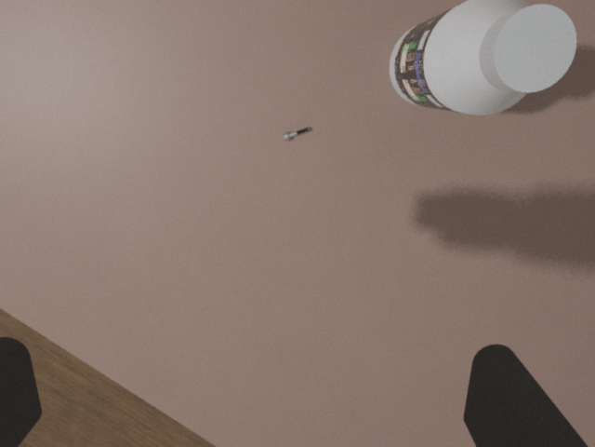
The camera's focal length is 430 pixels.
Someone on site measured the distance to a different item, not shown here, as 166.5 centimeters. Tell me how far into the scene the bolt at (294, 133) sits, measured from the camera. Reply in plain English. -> The range from the camera to the bolt at (294, 133) is 28.6 centimeters.
